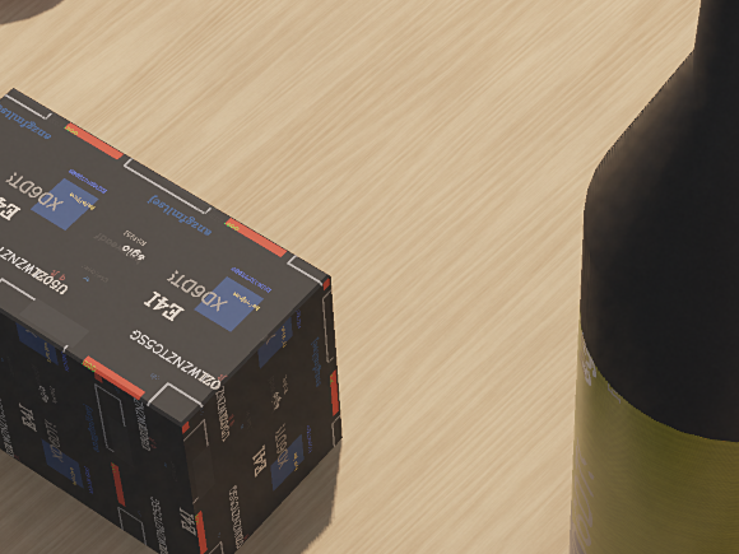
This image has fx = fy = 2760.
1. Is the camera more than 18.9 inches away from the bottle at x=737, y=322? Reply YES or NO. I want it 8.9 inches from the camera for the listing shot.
YES
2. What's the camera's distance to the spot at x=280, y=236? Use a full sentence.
The z-distance from the camera to the spot at x=280, y=236 is 34.5 inches.
